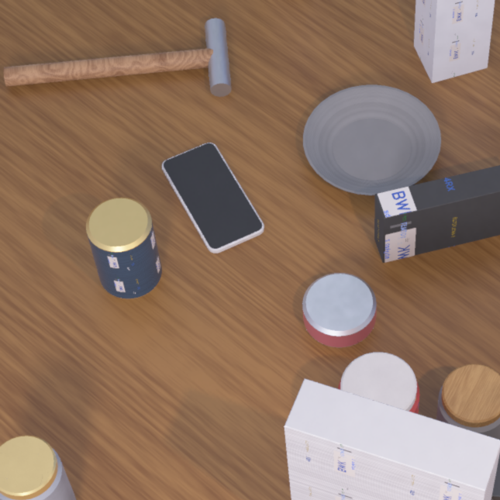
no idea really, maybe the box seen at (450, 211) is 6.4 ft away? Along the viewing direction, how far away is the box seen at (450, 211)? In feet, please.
The distance between the lens and the box seen at (450, 211) is 5.7 ft.

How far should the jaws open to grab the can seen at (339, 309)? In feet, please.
The can seen at (339, 309) measures 0.3 ft across.

